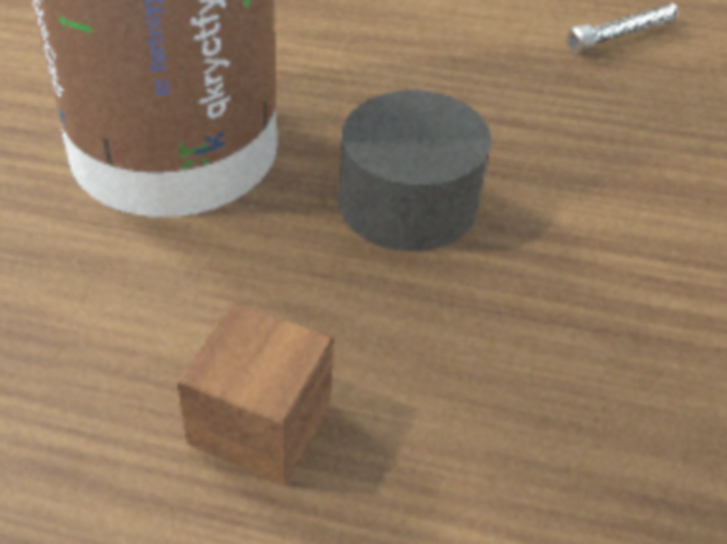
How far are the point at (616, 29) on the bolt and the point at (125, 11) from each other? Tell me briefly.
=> My estimate is 16 cm.
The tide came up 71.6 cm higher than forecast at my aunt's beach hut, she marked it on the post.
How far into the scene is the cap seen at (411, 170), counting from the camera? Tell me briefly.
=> Maybe 22.9 cm.
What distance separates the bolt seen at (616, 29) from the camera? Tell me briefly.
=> Looks like 30.3 cm.
